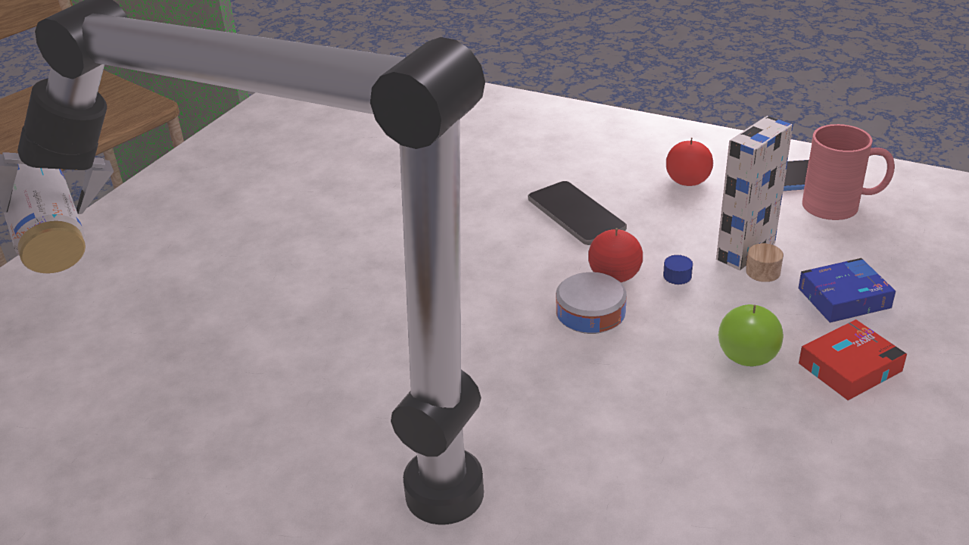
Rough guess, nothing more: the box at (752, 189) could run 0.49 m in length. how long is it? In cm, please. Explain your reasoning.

Distance ≈ 128.3 cm
Edge pixels: (740, 270), (763, 118)
Size in the image = √((763 − 740)² + (270 − 118)²) = 154 px
Focal length ≈ 1030 px
Physical size = distance × size in the image / focal length = 128.3 × 154 / 1030 = 19.2 cm
